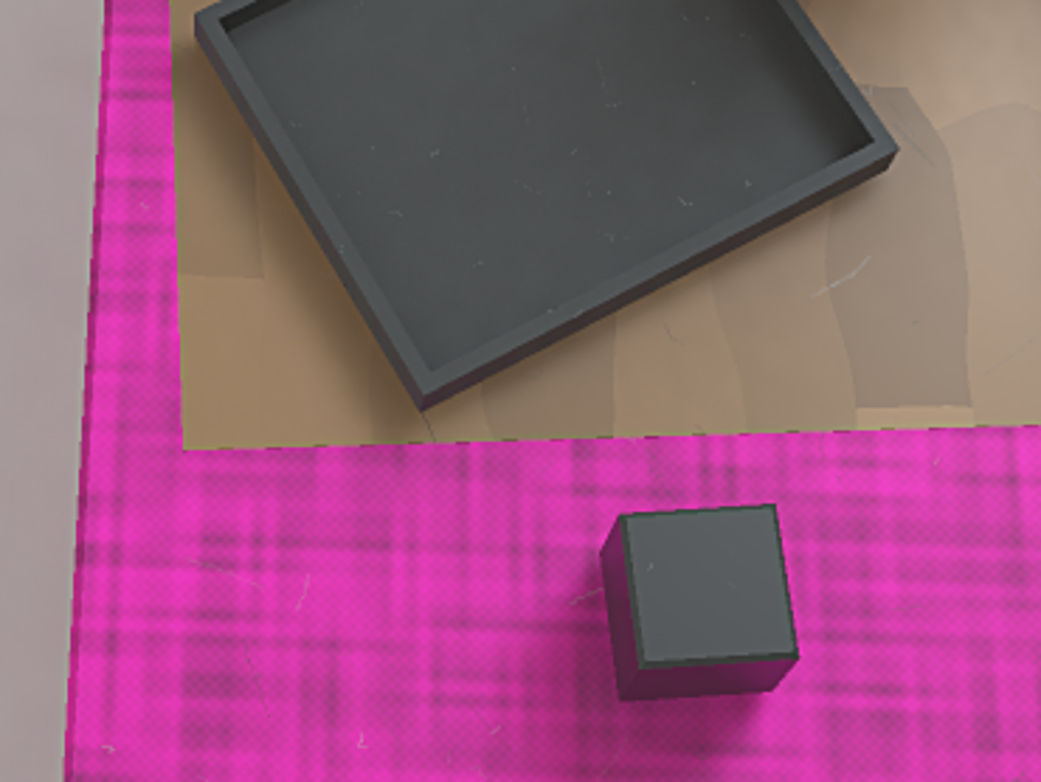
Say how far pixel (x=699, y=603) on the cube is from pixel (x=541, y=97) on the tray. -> approximately 4.8 inches
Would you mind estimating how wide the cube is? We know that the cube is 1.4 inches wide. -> 1.4 inches
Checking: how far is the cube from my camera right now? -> approximately 21.1 inches
